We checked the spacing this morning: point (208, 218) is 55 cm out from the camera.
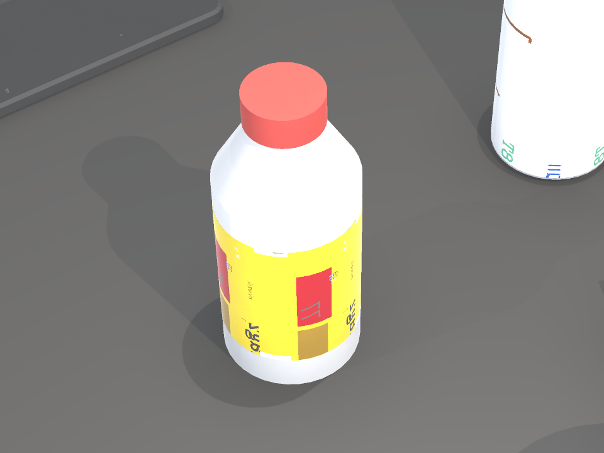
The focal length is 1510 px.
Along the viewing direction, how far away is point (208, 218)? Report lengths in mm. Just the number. 550
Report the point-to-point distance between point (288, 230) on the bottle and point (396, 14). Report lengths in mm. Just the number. 210
